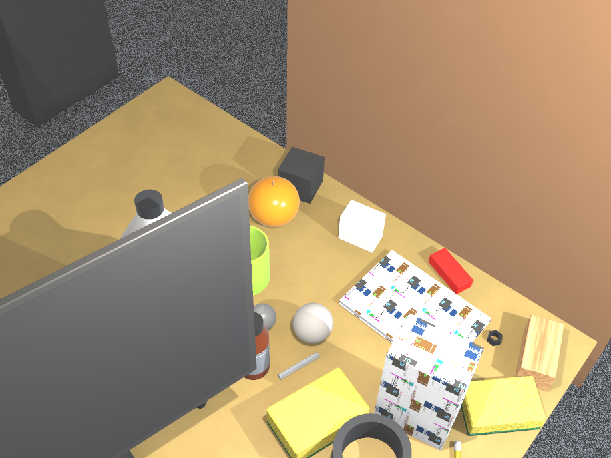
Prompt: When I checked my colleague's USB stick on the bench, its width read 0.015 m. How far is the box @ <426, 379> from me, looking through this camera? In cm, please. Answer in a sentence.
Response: That's 90.3 cm.

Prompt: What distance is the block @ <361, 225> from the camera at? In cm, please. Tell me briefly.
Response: About 117.7 cm.

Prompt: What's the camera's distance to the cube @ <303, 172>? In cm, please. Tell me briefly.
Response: 123.9 cm or so.

